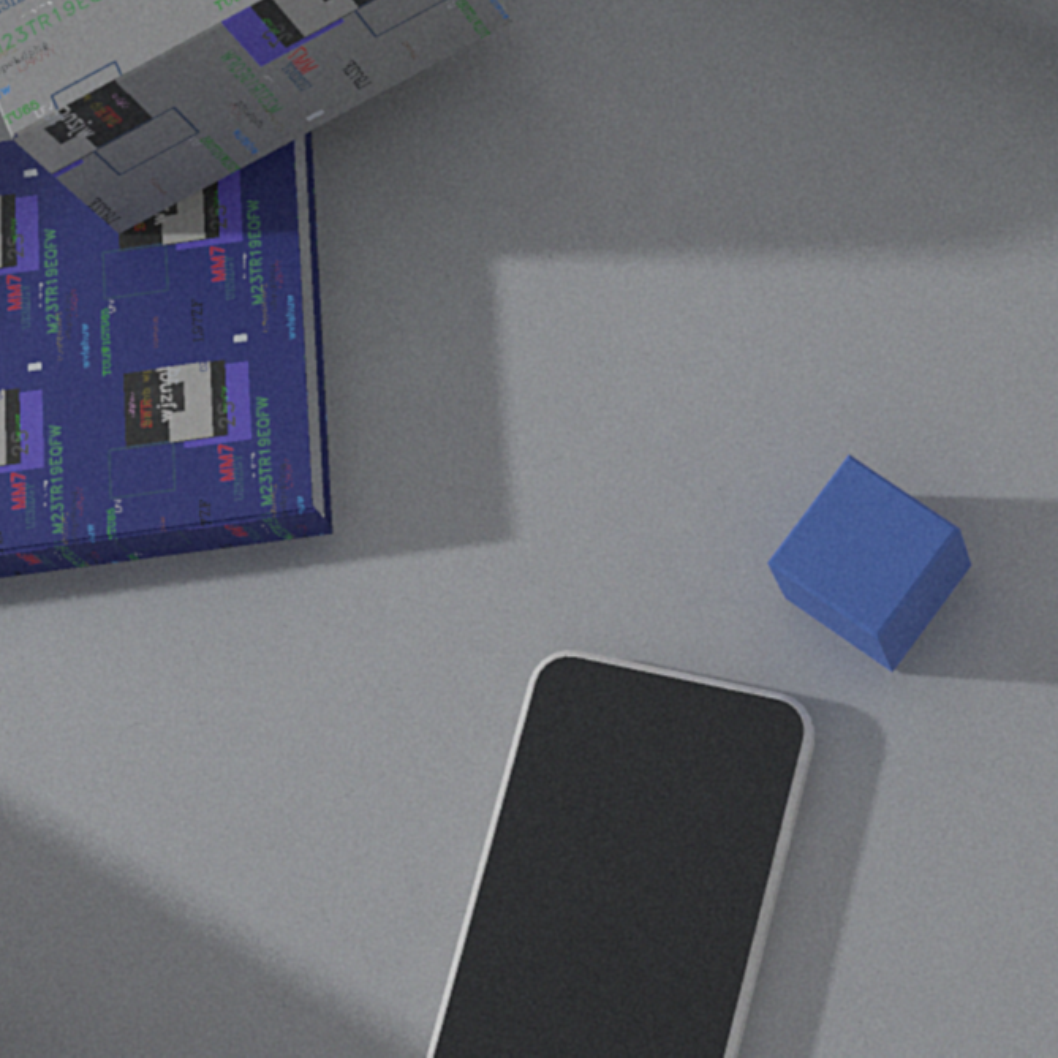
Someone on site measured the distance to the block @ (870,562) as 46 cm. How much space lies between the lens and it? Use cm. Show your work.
Distance from the camera ≈ 46.0 cm, as given
No estimate is needed, so the answer is 46.0 cm.
